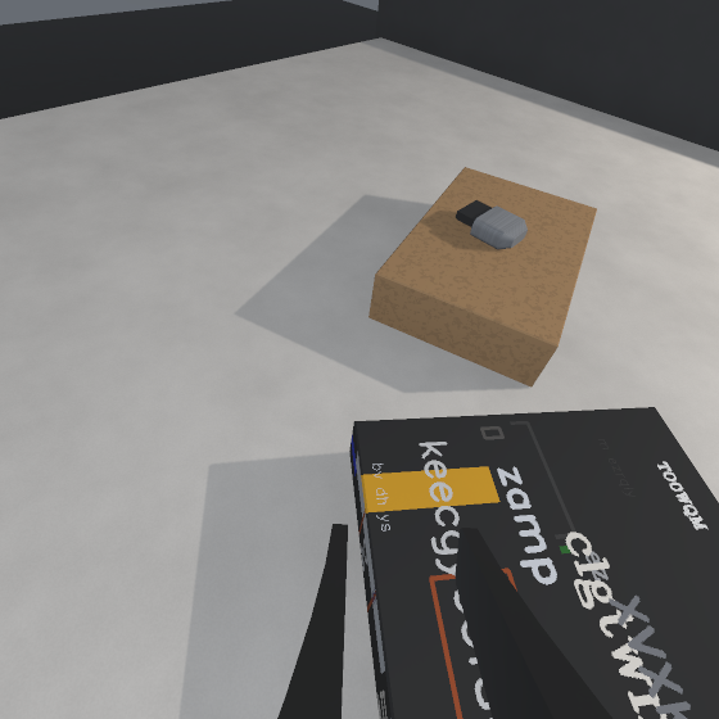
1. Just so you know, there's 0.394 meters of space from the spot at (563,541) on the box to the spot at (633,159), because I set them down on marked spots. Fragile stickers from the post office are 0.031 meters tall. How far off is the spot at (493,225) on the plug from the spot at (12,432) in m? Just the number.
0.227
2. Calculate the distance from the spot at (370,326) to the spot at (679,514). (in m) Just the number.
0.143
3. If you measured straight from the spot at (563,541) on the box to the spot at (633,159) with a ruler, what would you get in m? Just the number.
0.394
